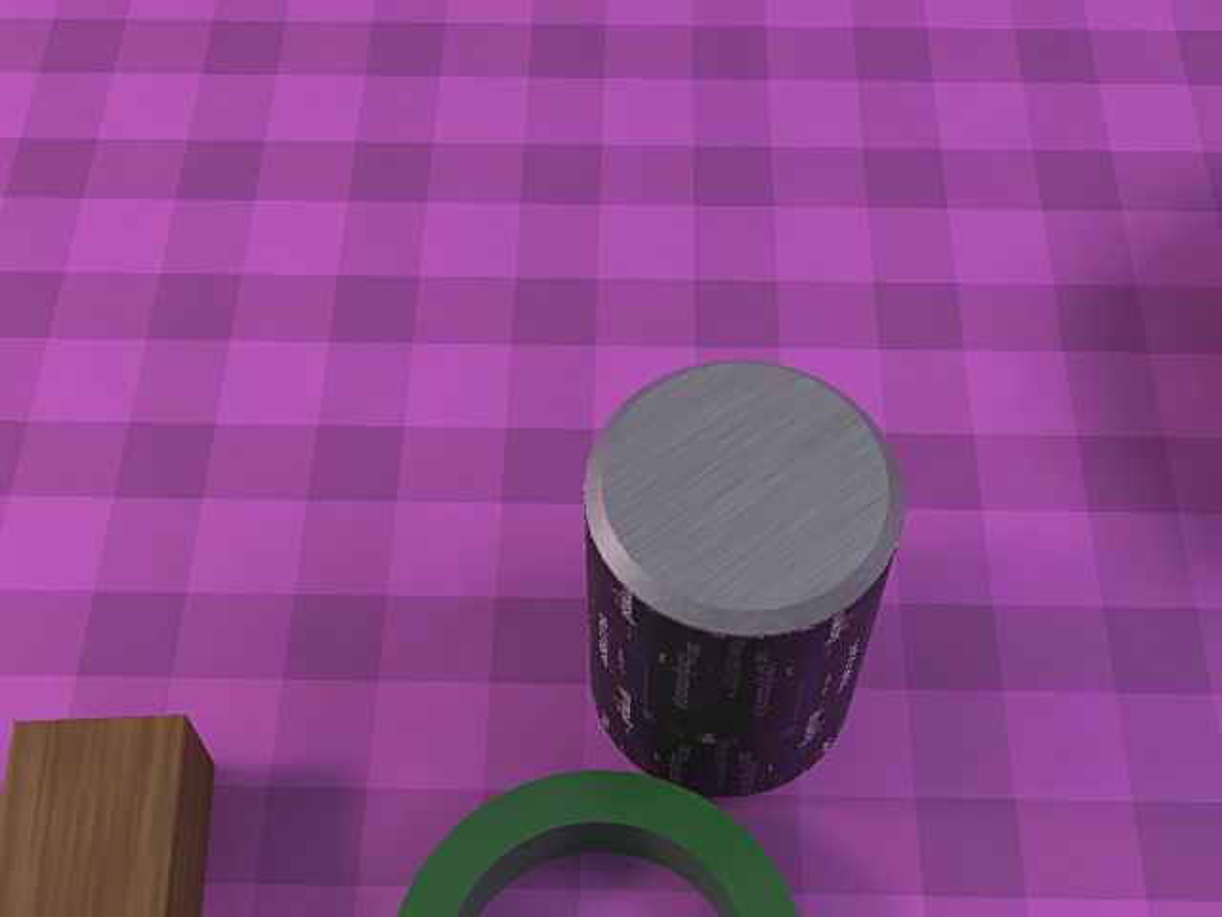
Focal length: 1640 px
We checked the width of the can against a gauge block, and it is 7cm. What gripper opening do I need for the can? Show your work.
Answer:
True size ≈ 7.0 cm, as given
So the width is 7.0 cm.
